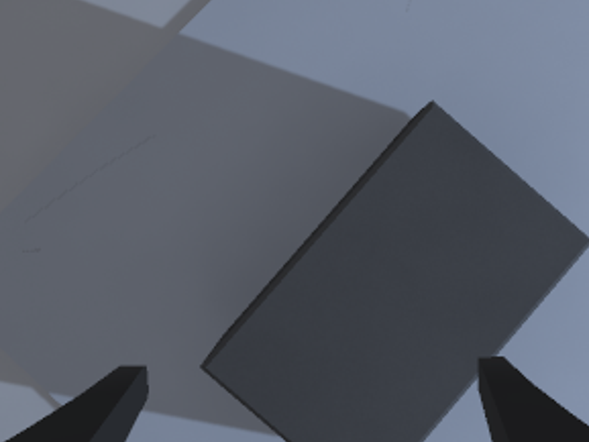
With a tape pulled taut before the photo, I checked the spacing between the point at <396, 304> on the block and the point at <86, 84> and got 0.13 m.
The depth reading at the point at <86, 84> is 0.29 m.
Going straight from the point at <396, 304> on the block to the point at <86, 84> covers 0.13 m.
